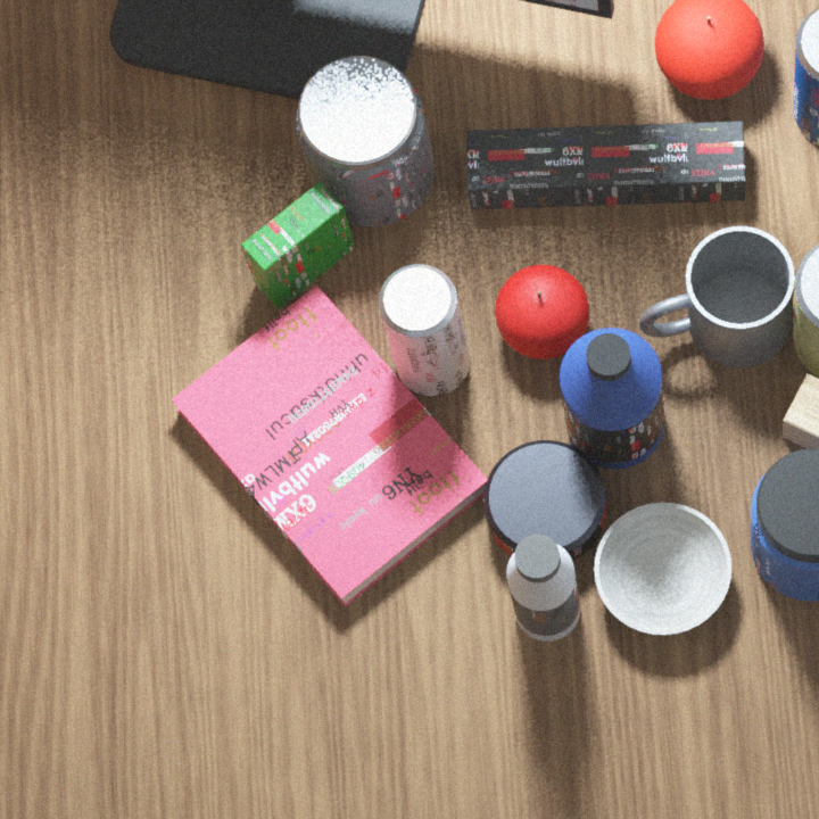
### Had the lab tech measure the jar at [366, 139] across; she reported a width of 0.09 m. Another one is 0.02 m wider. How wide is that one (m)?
0.11 m

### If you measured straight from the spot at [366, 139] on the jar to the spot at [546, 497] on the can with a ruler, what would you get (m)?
0.28 m

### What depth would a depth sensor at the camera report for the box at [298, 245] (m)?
2.5 m

